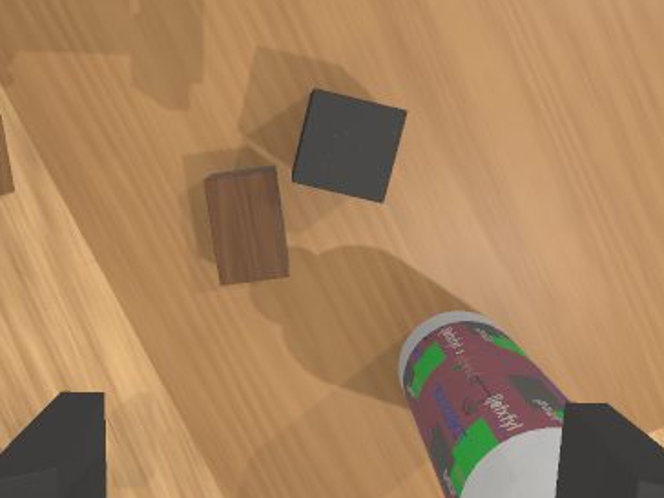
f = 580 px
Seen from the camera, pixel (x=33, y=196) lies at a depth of 28.4 cm.
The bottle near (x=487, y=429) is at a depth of 21.2 cm.
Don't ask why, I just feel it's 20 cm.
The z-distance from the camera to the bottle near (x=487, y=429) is 21.2 cm.
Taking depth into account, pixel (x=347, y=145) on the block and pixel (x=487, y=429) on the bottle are 11.6 cm apart.
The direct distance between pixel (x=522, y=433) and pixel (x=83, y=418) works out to 15.3 cm.
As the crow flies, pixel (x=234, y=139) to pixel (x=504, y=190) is 13.8 cm.
